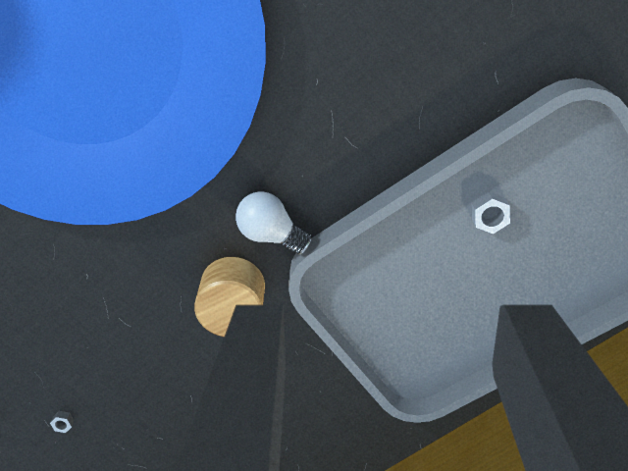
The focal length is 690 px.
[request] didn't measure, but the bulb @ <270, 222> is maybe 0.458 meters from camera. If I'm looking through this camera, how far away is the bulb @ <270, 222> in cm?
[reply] 37.8 centimetres
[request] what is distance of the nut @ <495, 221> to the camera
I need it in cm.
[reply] 39.9 centimetres
